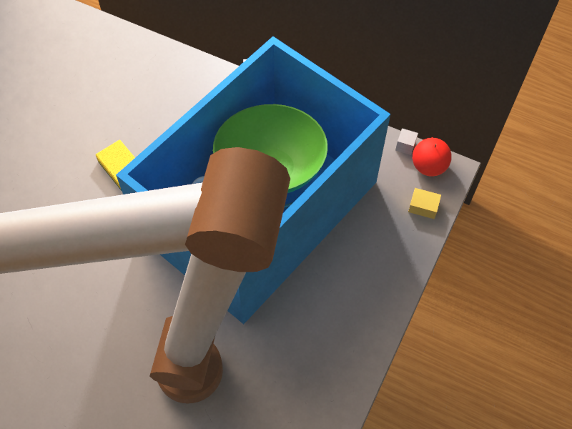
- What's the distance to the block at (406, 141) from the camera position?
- about 57.3 inches
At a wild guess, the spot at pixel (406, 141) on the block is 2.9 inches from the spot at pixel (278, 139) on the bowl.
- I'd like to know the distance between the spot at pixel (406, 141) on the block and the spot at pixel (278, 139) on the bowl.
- about 10.3 inches
